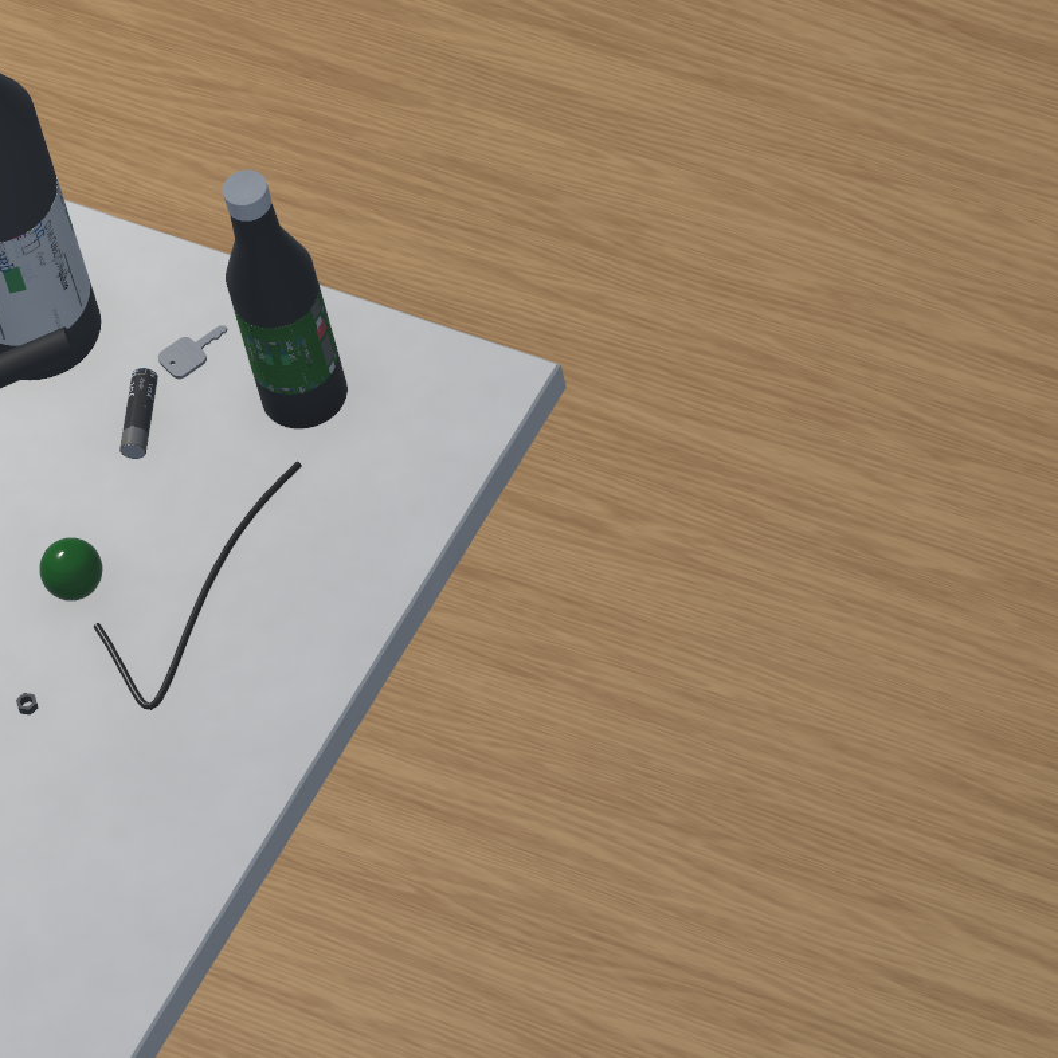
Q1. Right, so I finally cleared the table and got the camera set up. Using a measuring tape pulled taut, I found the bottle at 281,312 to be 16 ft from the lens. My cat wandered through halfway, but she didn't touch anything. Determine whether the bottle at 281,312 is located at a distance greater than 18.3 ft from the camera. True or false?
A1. false

